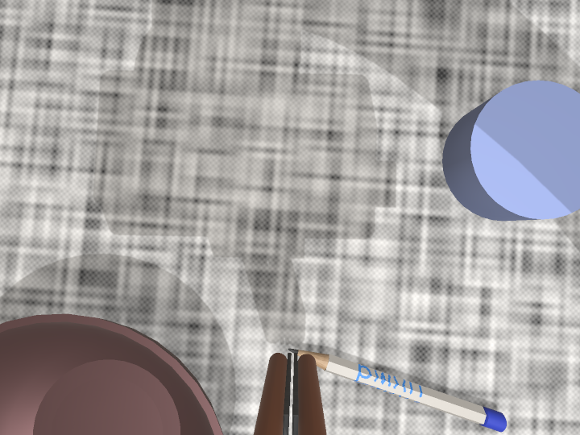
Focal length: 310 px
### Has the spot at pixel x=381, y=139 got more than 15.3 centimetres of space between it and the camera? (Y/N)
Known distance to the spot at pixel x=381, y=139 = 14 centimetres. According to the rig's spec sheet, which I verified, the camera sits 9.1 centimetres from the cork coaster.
N

